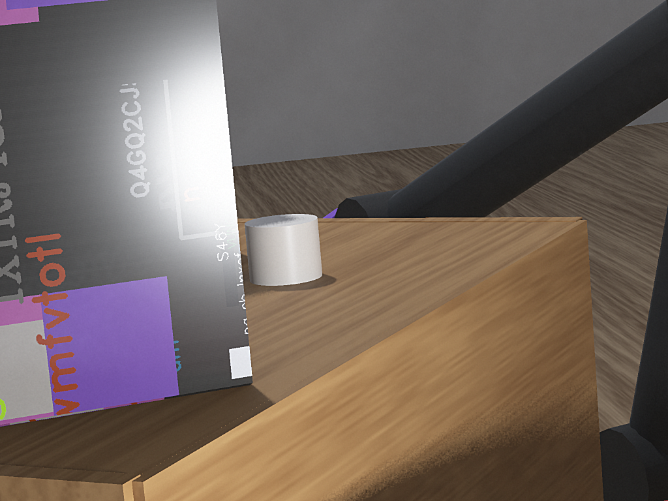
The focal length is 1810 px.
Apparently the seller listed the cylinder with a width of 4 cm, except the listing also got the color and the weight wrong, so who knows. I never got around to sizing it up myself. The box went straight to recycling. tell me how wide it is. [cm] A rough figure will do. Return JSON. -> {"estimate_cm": 3}
